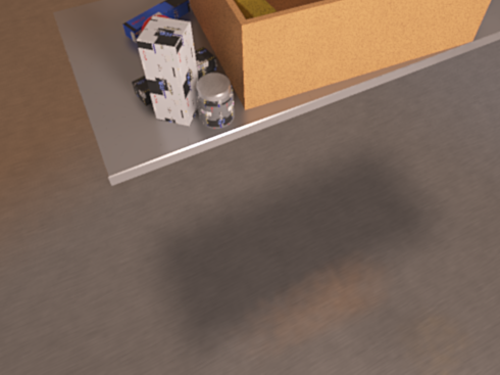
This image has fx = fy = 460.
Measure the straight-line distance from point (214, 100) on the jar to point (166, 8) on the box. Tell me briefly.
About 15.6 inches, straight-line.
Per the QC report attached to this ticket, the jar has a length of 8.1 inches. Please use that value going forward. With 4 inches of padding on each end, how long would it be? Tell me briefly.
Going by the figure you gave, it's 16.1 inches.
